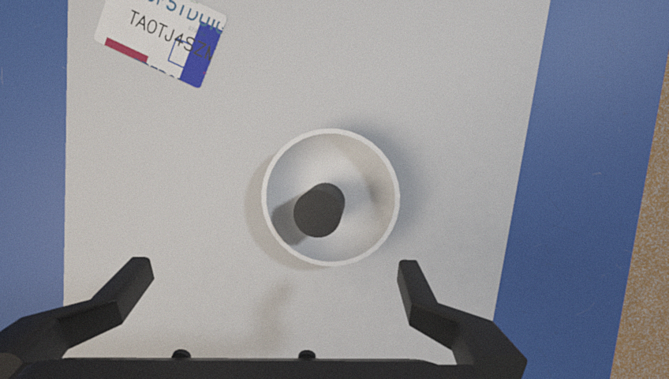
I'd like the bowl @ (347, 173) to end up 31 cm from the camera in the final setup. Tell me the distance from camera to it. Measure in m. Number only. 0.241
